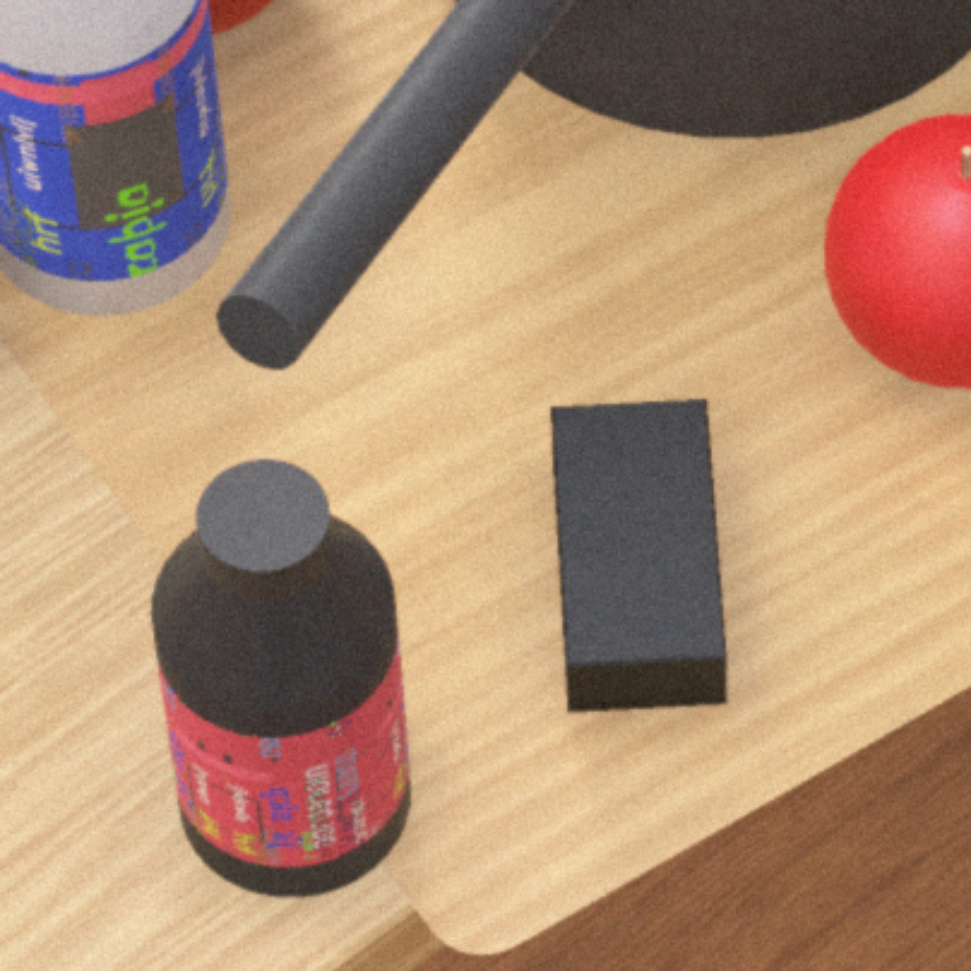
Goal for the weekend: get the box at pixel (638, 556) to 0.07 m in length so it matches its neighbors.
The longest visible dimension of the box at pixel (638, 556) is 0.08 m.
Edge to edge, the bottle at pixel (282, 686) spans 0.05 m.
